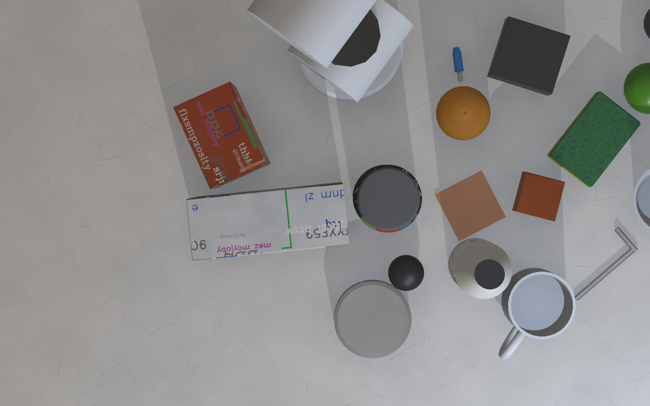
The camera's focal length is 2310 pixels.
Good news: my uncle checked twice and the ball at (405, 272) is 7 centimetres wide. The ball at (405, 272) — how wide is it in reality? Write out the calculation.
Physical size = 7.0 cm, as given
So the width is 7.0 cm.
